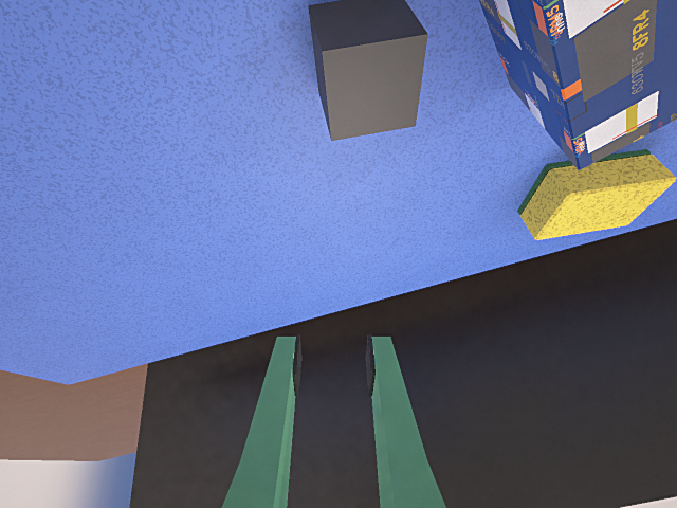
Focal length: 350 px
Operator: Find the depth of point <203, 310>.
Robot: about 41.5 cm
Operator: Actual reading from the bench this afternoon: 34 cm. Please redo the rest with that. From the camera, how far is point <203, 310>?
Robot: 34 cm
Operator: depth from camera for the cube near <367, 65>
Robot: about 12.9 cm
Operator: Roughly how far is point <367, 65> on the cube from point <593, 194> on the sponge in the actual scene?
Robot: about 19.8 cm
